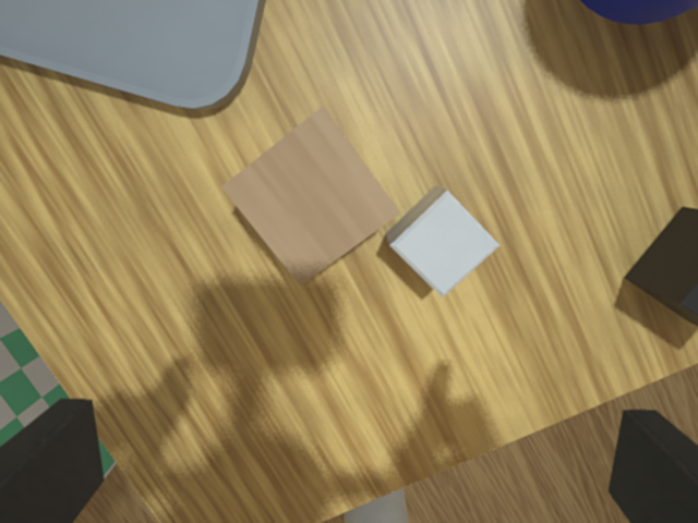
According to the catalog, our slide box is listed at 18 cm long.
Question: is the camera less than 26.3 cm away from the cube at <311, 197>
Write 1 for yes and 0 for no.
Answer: 1

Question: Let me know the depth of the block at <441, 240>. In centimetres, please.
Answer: 17.8 cm

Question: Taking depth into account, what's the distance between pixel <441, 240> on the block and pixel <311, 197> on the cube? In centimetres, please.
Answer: 5.3 cm

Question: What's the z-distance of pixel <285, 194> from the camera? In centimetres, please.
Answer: 16 cm

